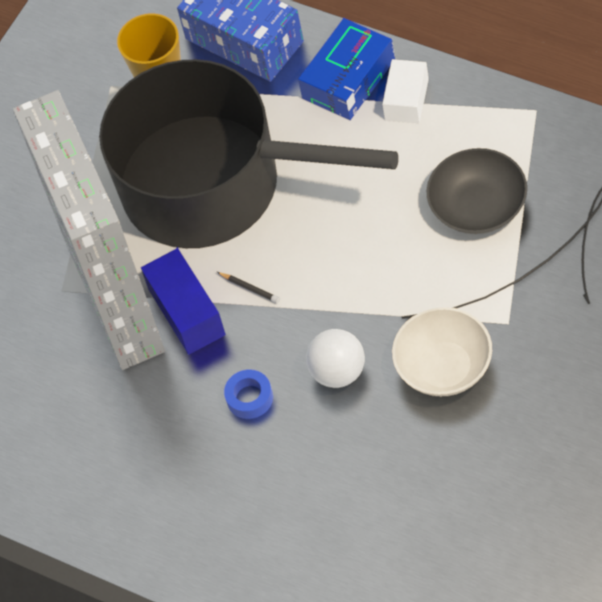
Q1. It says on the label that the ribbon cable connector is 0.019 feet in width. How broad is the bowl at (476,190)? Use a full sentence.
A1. Measured across, the bowl at (476,190) comes to 0.4 feet.

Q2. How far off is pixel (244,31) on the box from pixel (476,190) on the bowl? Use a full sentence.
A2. Measured point to point, pixel (476,190) on the bowl and pixel (244,31) on the box are 1.2 feet apart.

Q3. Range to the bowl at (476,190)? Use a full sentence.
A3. The bowl at (476,190) is at a depth of 9.3 feet.

